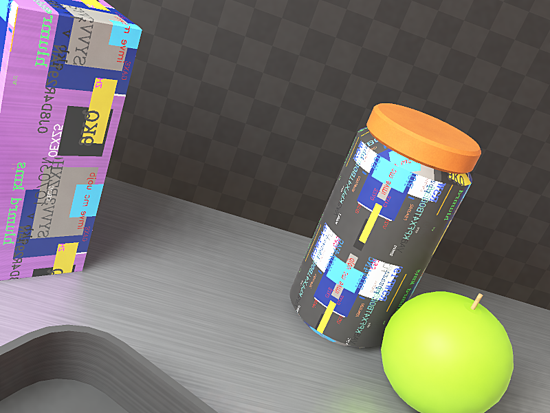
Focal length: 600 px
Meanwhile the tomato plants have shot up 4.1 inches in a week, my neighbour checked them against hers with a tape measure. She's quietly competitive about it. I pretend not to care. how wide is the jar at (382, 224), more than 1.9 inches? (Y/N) Y
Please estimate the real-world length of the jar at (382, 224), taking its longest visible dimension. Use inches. 6.3
